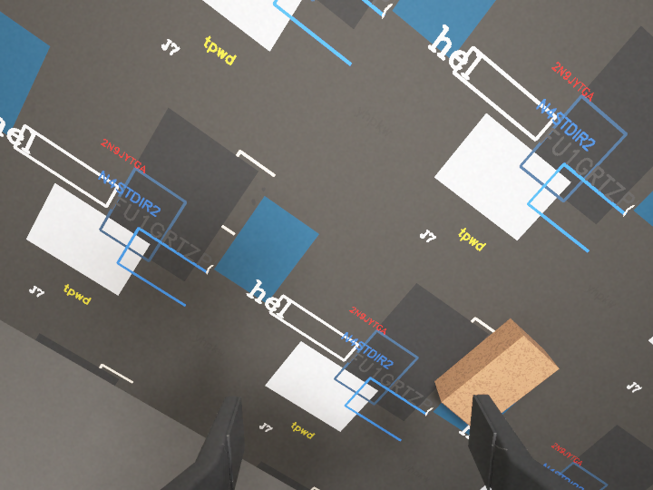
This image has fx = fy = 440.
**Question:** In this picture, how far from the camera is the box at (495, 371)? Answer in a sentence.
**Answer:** The depth is 27.1 centimetres.

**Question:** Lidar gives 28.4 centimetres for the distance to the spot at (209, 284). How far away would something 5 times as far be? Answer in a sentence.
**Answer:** That comes to 142 centimetres.

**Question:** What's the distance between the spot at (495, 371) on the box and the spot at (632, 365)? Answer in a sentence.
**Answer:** It comes to 10.2 centimetres.

